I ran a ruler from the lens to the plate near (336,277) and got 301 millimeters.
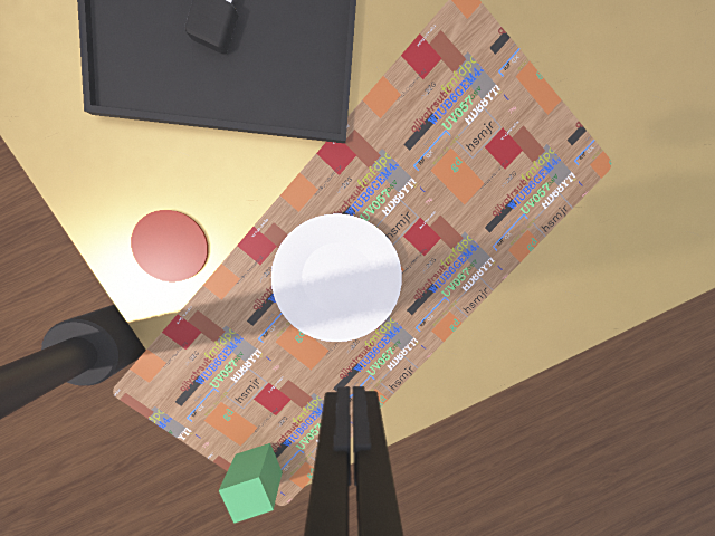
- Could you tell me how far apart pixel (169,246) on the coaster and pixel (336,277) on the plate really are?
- 189 millimeters
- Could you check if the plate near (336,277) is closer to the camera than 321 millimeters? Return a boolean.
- true
